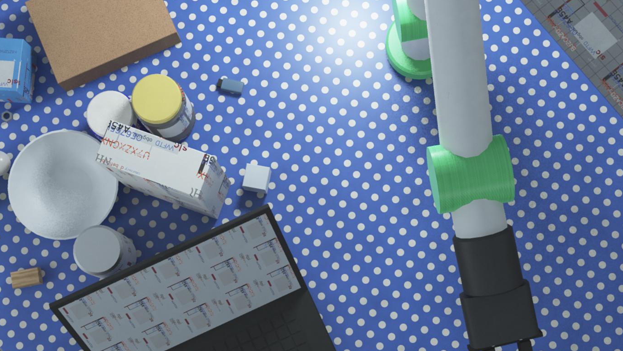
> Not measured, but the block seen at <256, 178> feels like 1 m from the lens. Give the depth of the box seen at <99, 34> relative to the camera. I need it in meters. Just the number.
1.72
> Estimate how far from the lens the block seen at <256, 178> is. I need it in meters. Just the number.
1.69
